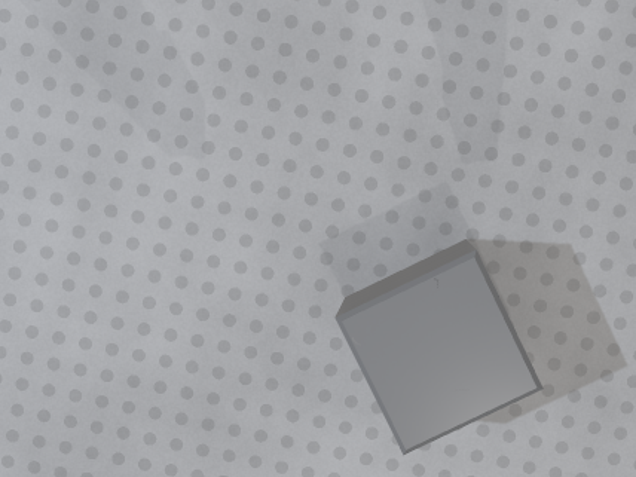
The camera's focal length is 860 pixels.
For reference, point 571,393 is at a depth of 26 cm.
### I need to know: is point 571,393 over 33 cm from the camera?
Nope.

